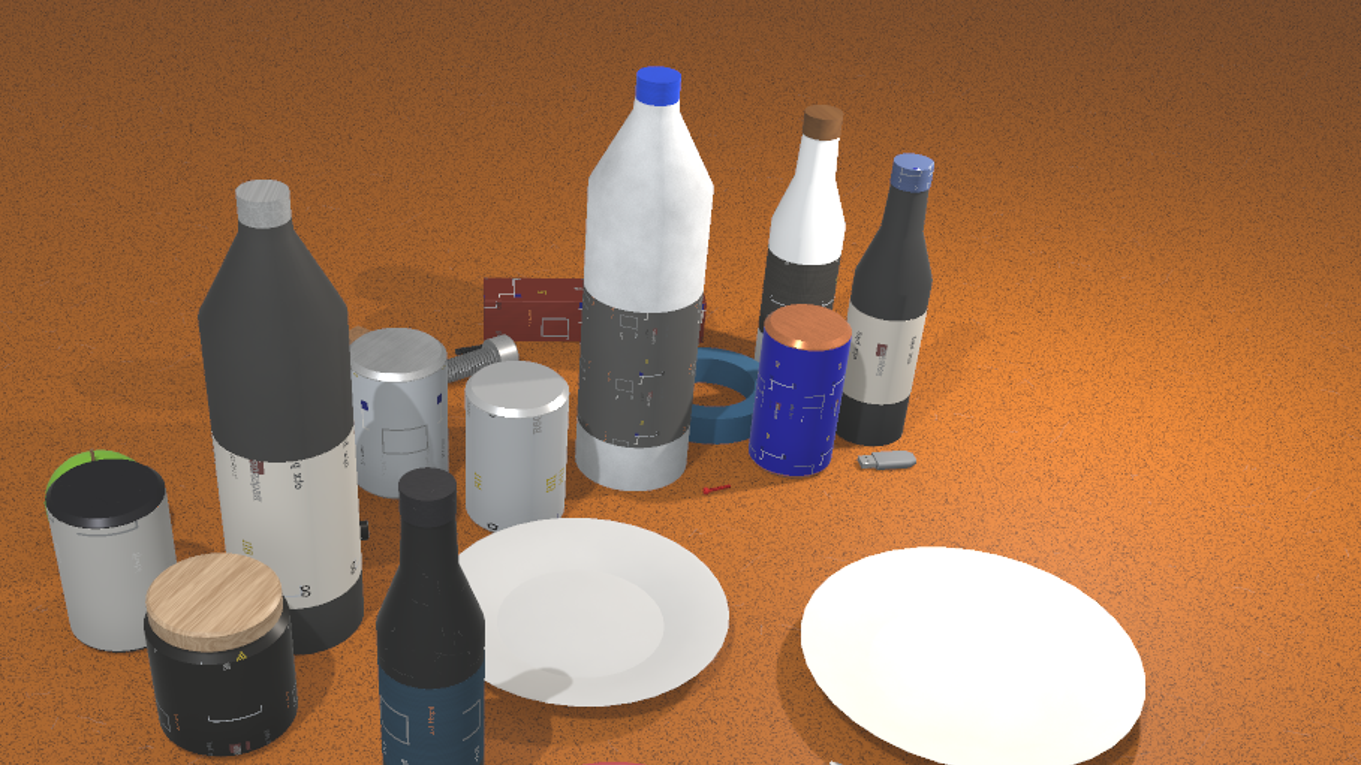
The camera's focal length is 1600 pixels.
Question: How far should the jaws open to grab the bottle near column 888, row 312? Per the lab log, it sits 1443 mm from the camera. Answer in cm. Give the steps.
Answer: Distance from the camera = 144.3 cm, as given
Endpoints: (850, 292), (925, 306)
Size in the image = sqrt((925 - 850)^2 + (306 - 292)^2) = 76 px
Actual size = distance from the camera * size in the image / focal length = 144.3 * 76 / 1600 = 6.9 cm
